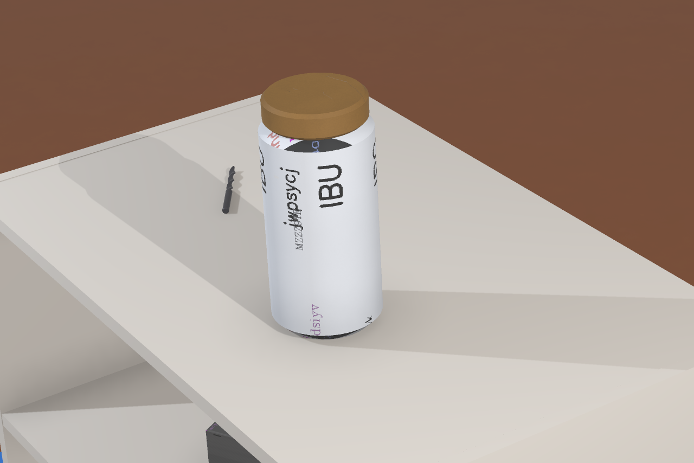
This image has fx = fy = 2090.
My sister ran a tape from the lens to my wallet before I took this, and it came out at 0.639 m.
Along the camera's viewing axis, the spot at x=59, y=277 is 1.242 m out.
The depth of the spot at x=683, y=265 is 3.453 m.
